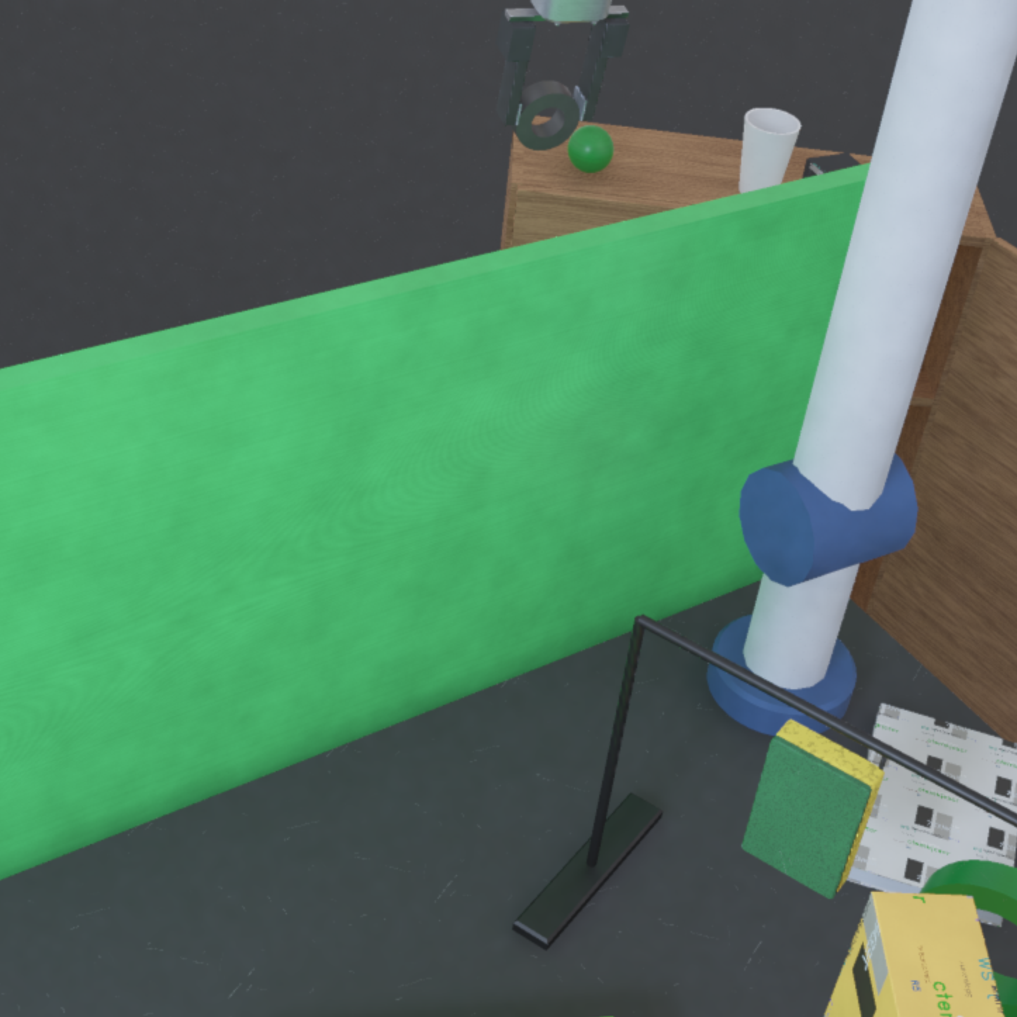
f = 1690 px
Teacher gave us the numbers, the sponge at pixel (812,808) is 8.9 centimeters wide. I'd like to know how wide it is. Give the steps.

Real size = 8.9 cm (as stated)
So the width is 8.9 cm.
